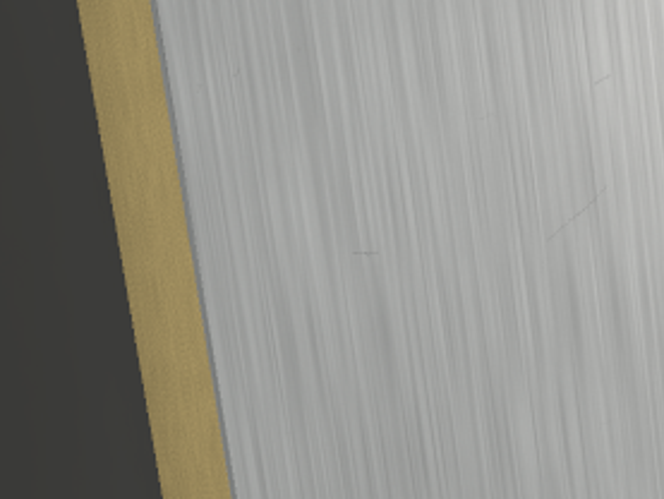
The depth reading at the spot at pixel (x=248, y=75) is 20.4cm.
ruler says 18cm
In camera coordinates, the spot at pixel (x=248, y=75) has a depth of 18cm.
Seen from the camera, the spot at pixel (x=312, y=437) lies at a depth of 18.8cm.
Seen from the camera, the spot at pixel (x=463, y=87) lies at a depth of 17.5cm.
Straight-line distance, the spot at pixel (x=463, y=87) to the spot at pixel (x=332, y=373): 6.3cm.
